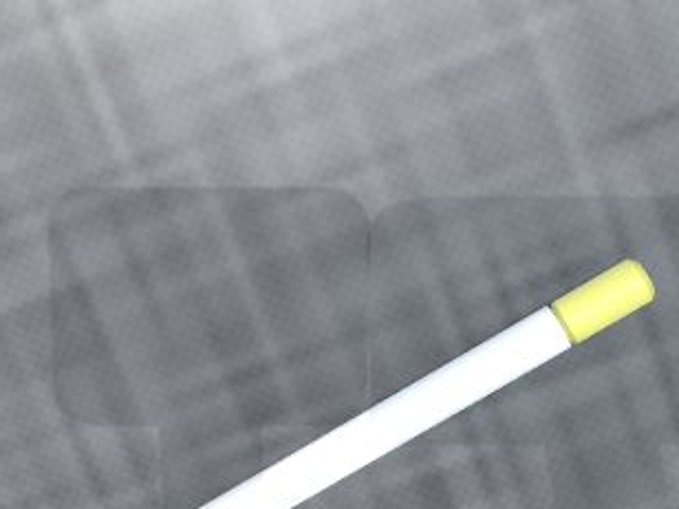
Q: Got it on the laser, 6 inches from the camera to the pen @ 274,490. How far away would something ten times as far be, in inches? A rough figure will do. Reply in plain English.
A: That would be 60 inches.
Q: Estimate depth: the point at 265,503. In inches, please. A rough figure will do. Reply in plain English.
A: The depth is 6 inches.
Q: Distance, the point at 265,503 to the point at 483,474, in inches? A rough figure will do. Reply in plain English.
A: Straight line: 1 inch.
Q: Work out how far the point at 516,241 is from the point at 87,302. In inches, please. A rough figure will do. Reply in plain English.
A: Straight line: 2 inches.
